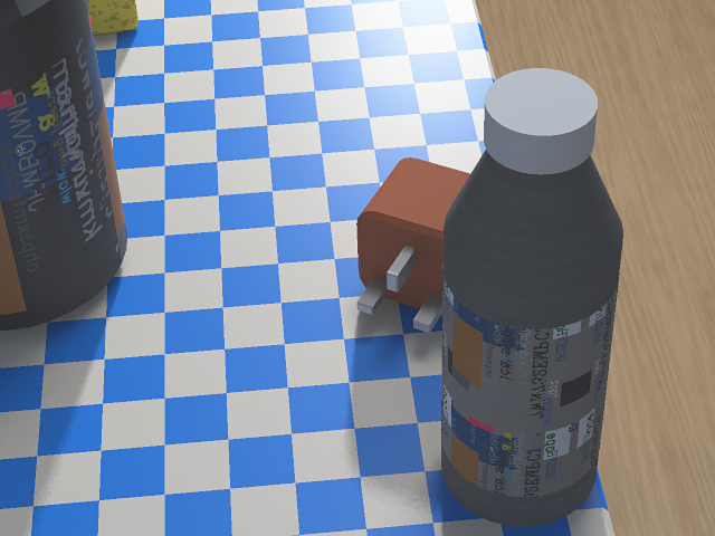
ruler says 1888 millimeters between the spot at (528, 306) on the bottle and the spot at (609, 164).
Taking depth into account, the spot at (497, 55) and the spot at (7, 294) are 1996 millimeters apart.
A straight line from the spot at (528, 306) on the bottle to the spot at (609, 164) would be 1888 millimeters long.
